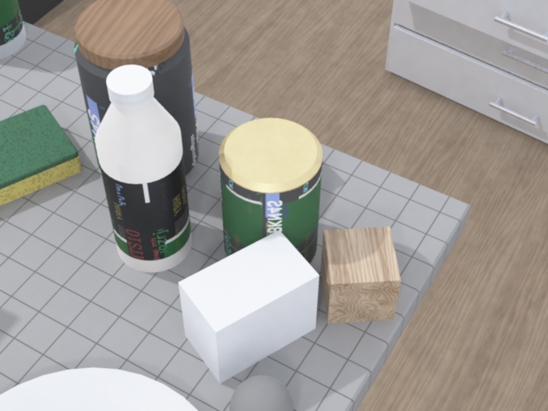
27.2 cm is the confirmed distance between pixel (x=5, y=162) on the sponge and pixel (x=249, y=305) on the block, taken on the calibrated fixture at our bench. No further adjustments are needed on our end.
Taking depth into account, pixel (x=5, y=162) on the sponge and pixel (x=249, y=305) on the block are 27.2 cm apart.
